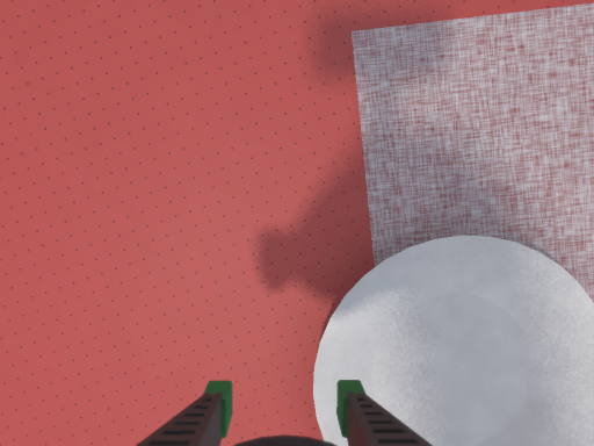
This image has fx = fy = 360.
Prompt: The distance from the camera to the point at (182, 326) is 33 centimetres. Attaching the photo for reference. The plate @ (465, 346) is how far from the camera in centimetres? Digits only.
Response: 32.9

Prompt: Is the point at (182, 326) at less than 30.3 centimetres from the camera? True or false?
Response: false

